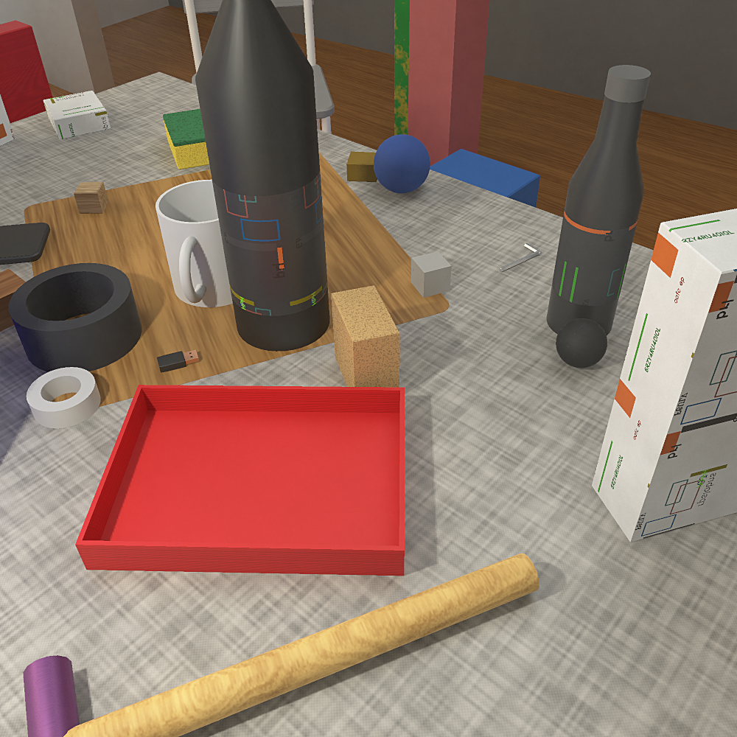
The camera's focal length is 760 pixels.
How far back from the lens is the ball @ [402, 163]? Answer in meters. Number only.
0.86
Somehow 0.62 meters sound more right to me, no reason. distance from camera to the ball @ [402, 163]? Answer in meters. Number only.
0.86
